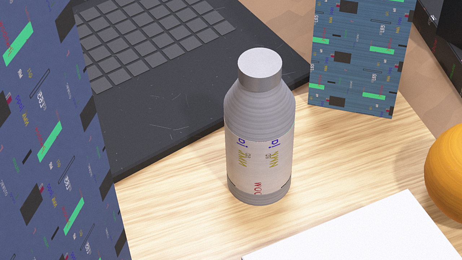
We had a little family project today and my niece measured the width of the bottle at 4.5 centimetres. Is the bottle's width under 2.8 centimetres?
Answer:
no
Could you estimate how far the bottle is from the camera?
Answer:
45.1 centimetres.
